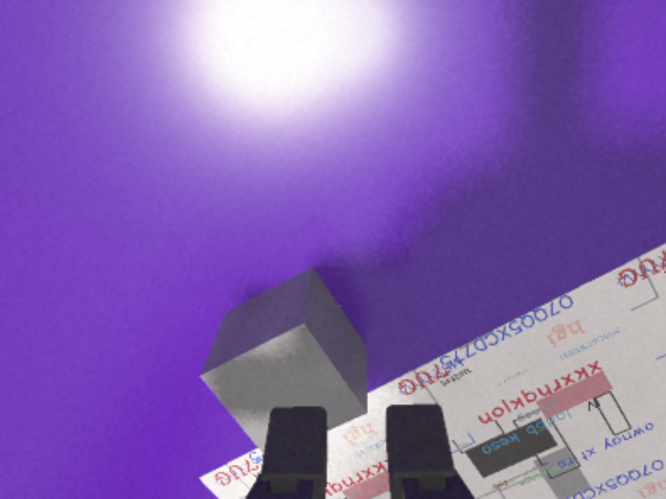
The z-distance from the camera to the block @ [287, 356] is 12.9 cm.
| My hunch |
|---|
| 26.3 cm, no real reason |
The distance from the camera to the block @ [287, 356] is 12.9 cm.
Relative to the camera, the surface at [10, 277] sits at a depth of 15.3 cm.
